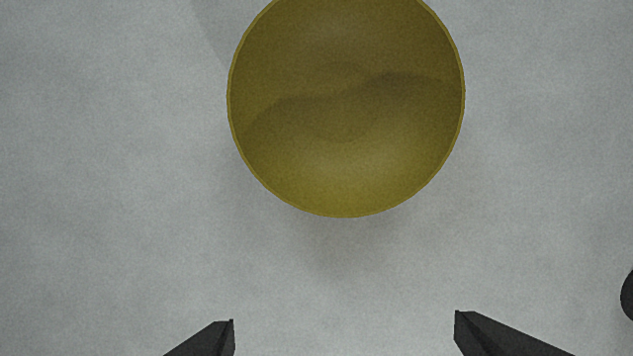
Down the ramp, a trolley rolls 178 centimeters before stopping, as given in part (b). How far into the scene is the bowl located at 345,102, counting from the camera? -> 37 centimeters.
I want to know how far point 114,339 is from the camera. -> 42 centimeters.
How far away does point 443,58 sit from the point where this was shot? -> 32 centimeters.
